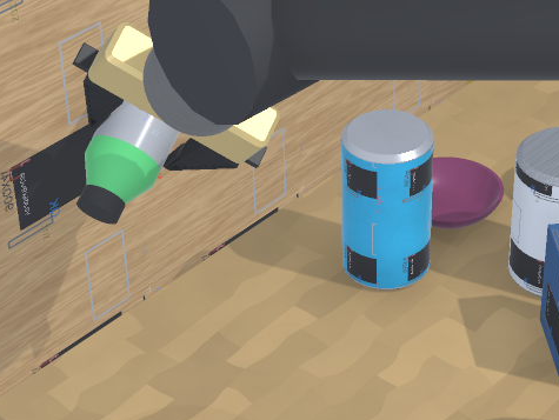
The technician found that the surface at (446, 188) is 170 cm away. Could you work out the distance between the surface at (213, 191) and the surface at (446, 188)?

It comes to 23.1 cm.

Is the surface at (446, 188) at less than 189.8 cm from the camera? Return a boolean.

true

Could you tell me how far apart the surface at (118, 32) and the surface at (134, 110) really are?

It comes to 16.1 cm.

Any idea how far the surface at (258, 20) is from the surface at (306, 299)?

51.7 cm

